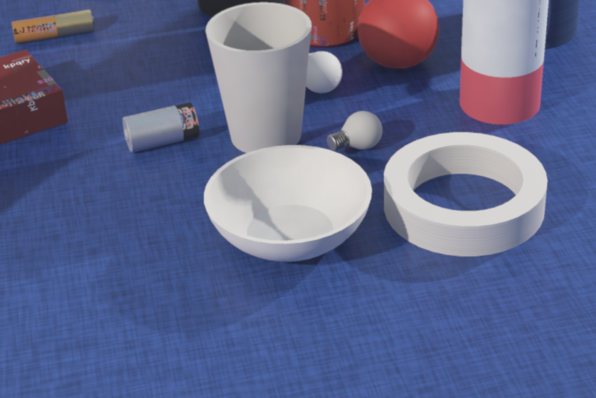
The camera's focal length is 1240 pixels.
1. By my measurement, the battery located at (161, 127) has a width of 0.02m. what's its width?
0.02m
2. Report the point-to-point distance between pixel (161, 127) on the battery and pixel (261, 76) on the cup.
0.074m
